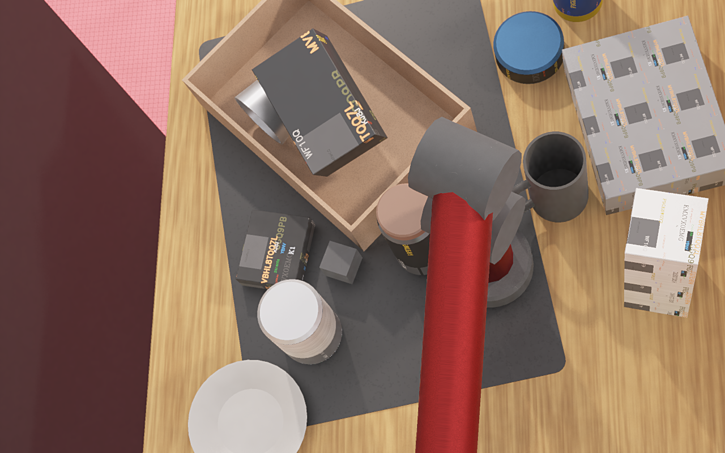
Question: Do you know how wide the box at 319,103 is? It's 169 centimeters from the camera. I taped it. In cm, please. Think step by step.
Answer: Depth = 169.0 cm, as given
Endpoints: (283, 124), (354, 81)
Size in pixels = sqrt((354 - 283)^2 + (124 - 81)^2) = 83 px
Focal length: about 1220 px
Real size = depth * size in pixels / focal length = 169.0 * 83 / 1220 = 11.5 cm
